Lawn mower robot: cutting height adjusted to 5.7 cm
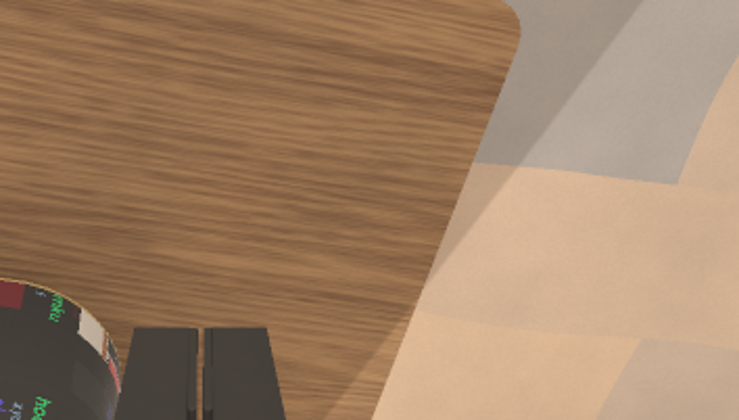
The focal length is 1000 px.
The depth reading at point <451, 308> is 29 cm.
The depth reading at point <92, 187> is 25 cm.
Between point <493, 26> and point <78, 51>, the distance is 10 cm.
